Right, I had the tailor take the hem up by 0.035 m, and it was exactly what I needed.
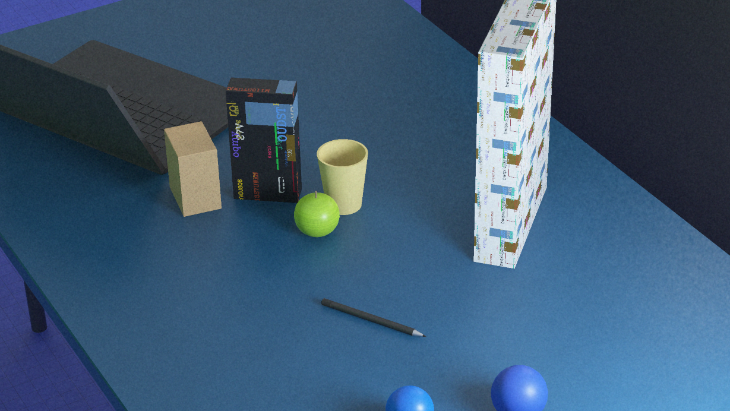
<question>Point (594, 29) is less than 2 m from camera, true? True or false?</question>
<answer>False</answer>
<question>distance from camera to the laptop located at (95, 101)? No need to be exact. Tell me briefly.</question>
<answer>The laptop located at (95, 101) has a depth from the camera of 2.4 m.</answer>
